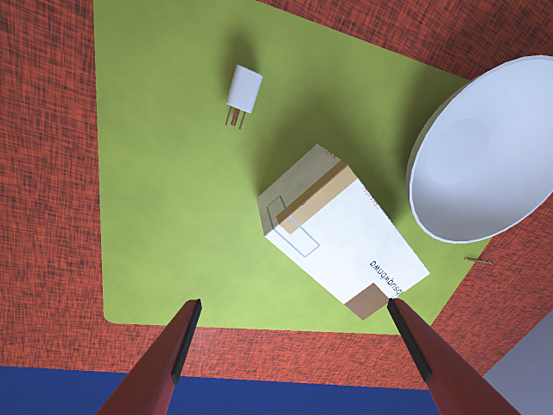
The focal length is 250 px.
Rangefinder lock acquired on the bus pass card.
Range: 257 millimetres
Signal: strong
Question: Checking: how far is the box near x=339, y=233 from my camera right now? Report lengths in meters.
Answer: 0.222 m

